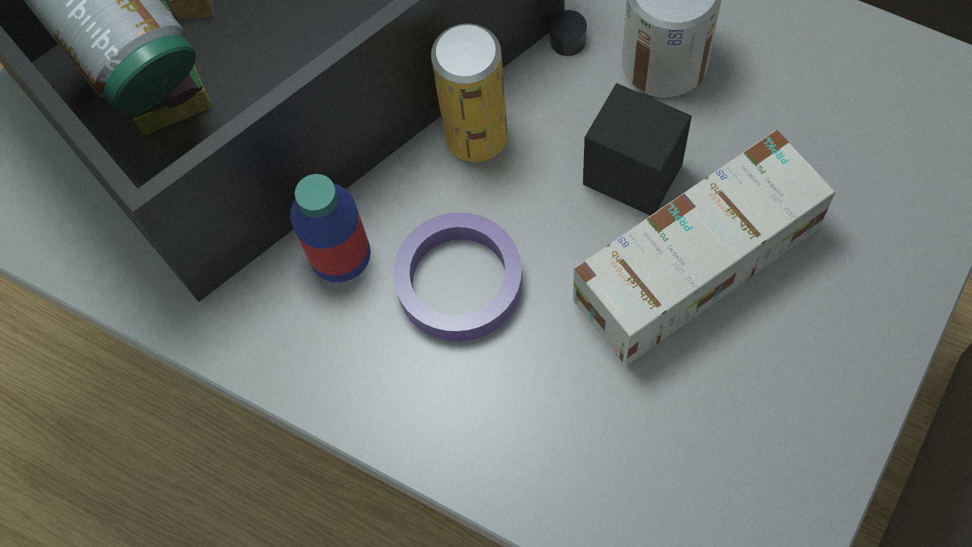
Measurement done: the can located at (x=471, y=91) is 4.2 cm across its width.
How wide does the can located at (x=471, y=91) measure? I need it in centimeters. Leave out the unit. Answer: 4.2
